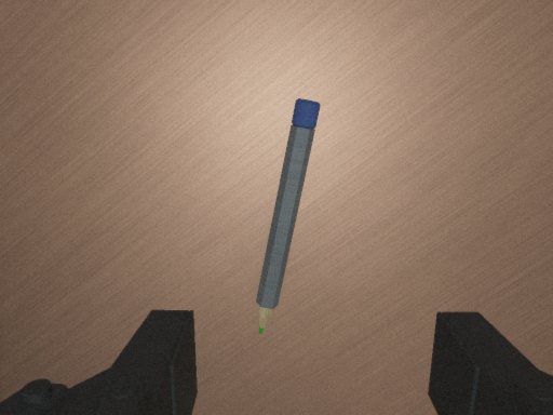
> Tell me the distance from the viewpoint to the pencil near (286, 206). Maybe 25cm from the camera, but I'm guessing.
20.3cm.
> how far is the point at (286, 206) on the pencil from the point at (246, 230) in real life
2.6cm.
